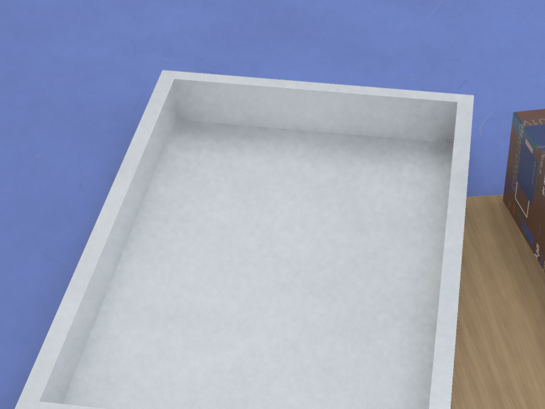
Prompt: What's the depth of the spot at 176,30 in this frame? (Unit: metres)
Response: 0.82

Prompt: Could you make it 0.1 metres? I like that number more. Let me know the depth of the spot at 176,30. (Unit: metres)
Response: 0.82

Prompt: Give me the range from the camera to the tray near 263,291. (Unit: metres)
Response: 0.62

